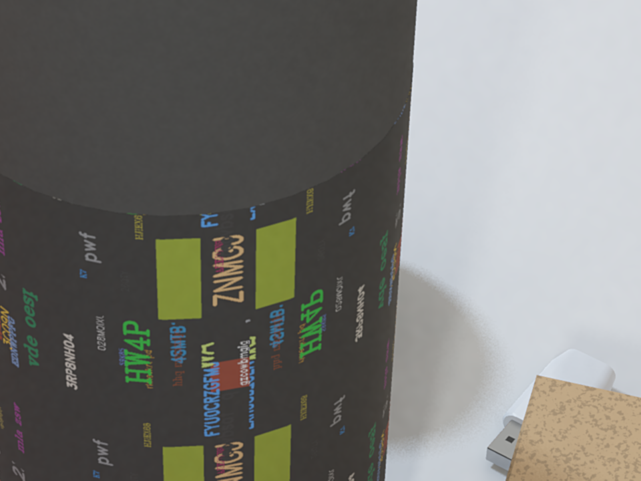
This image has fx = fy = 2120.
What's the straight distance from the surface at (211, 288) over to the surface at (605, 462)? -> about 0.12 m
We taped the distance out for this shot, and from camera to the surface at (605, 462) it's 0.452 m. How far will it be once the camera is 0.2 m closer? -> 0.252 m
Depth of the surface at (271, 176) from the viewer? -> about 0.358 m
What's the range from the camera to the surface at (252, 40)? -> about 0.337 m
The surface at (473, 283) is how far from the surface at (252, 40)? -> about 0.249 m
